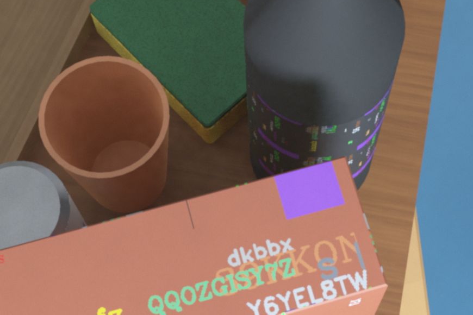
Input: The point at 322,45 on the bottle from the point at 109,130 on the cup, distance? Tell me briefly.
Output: 0.23 m
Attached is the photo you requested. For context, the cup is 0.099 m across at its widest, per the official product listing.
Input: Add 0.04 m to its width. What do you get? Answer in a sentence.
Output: That comes to 0.139 m.
